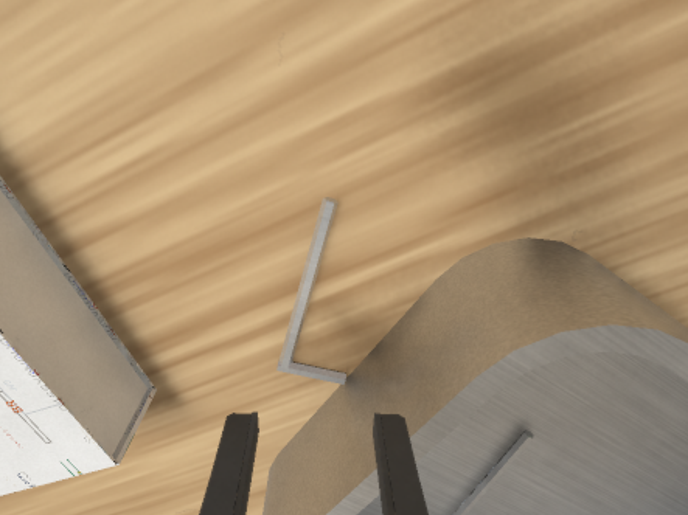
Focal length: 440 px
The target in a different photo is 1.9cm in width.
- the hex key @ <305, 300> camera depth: 14cm
